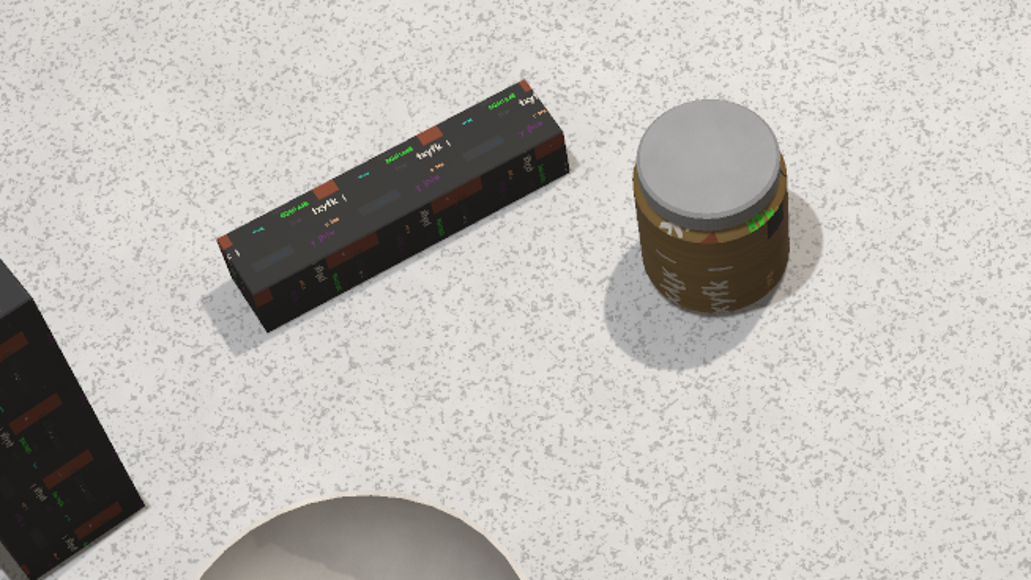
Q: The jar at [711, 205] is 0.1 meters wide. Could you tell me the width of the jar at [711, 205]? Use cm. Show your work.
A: Real span ≈ 10.0 cm (your figure)
Answer: 10.0 cm
